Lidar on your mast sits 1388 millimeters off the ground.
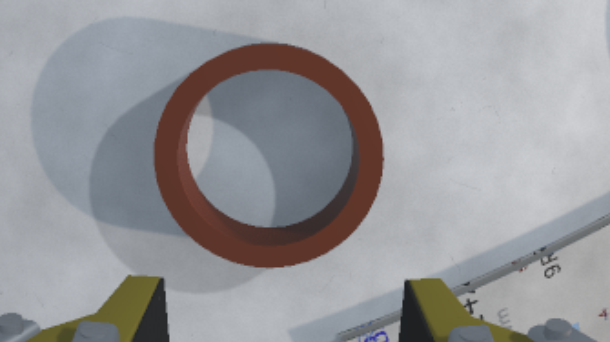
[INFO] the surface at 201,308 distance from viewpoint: 278 millimeters
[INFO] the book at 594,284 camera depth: 274 millimeters
